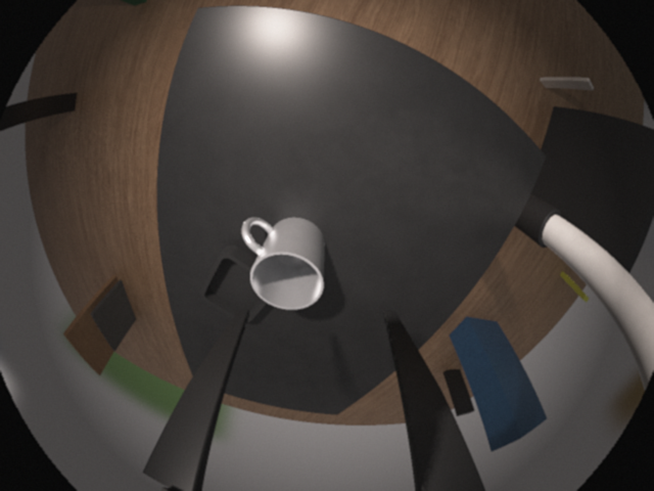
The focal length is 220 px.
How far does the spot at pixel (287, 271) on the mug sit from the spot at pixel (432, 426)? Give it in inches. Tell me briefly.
About 11.1 inches apart.
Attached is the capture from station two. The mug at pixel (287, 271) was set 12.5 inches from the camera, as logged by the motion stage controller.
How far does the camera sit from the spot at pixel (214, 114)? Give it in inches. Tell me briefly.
8.6 inches.
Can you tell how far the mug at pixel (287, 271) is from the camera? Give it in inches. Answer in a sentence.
You said it's 12.5 inches.
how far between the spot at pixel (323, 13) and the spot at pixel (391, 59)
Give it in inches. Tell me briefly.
40.3 inches
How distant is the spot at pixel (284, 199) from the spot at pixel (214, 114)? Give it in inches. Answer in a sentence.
I get 6.1 inches.
